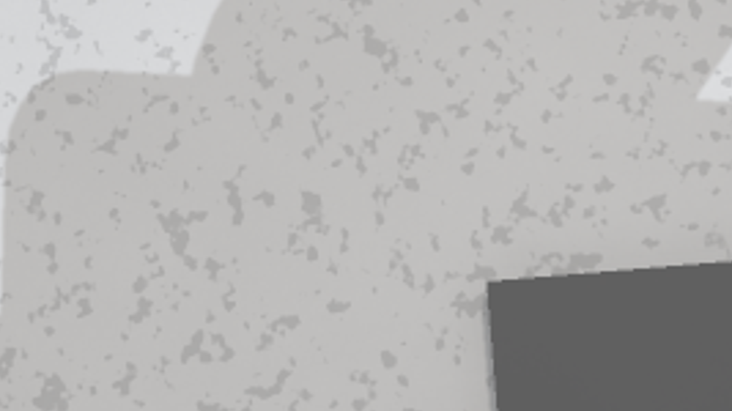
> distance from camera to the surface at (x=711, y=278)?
~5.7 inches
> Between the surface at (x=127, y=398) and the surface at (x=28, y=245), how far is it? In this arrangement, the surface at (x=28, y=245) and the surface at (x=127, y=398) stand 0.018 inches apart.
Roughly 1.1 inches. The 0.018 inches figure must have the wrong number or unit.
